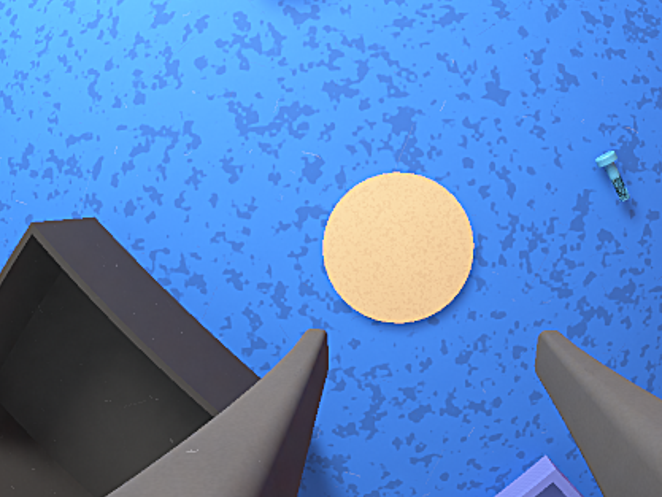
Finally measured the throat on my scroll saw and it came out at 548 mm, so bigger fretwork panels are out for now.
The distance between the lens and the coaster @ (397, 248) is 321 mm.
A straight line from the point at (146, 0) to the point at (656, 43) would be 364 mm long.
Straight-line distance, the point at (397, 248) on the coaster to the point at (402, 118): 83 mm.
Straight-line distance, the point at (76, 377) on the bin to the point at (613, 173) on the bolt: 403 mm.
